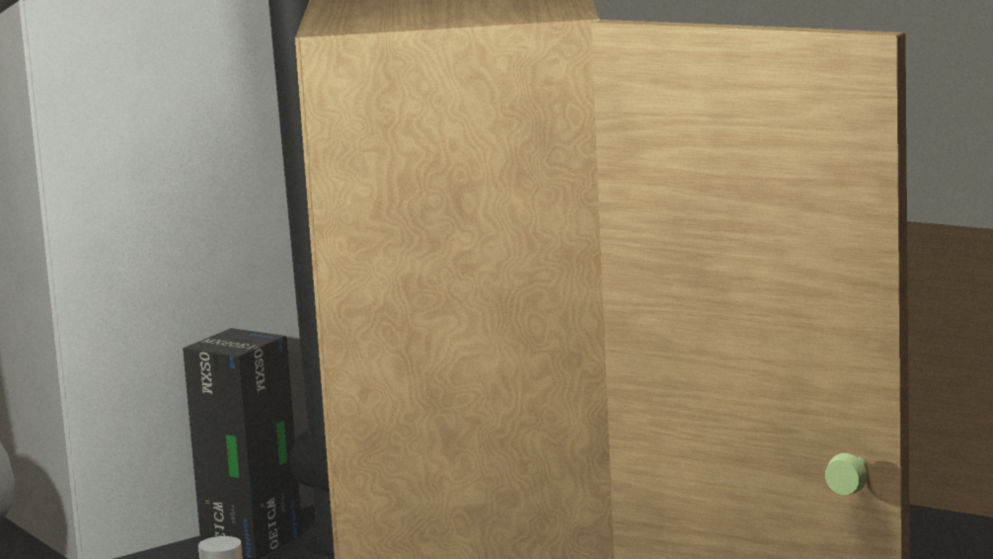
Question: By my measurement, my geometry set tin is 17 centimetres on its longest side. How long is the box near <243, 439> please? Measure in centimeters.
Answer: 22

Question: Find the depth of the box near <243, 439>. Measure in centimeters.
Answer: 241

